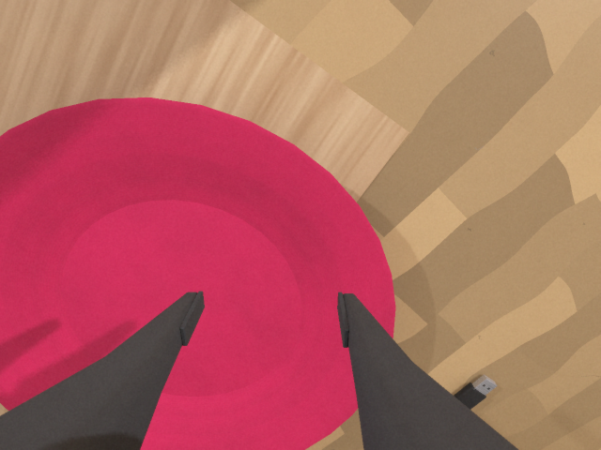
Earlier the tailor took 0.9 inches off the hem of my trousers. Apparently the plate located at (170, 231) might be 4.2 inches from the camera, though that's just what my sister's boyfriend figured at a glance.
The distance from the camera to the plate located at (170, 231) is 8.1 inches.
